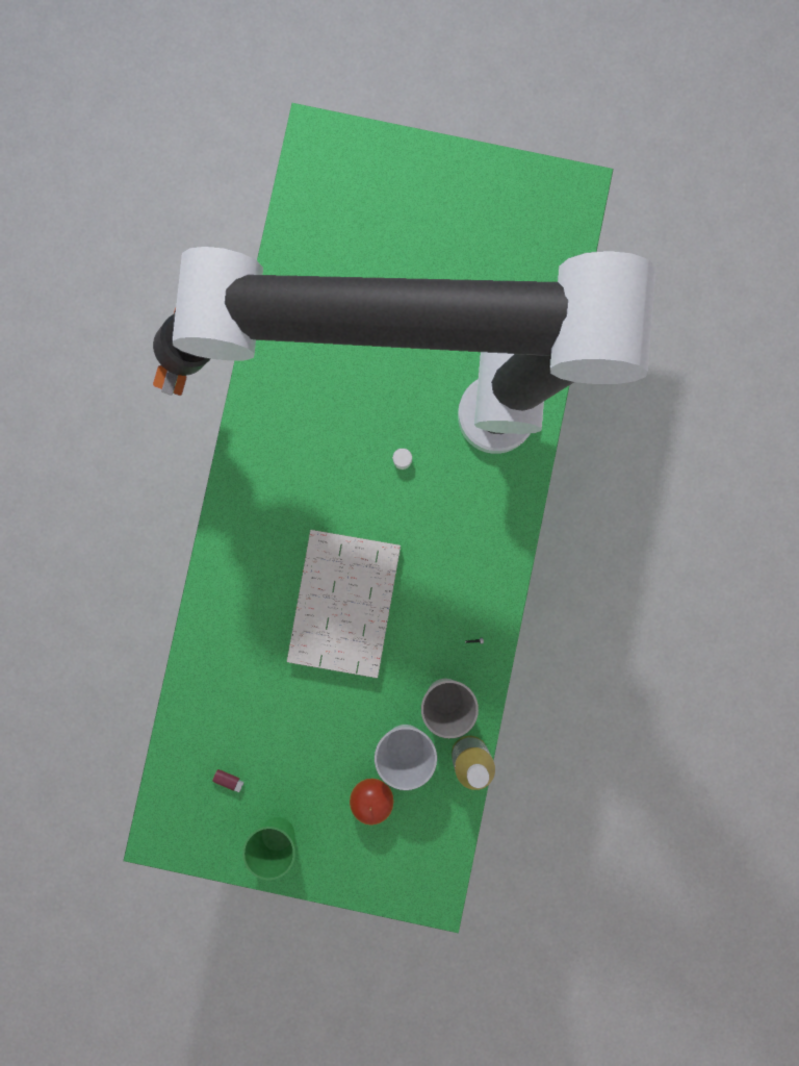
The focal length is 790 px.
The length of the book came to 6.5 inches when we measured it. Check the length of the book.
6.5 inches end to end.

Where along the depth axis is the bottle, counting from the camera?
35.1 inches.

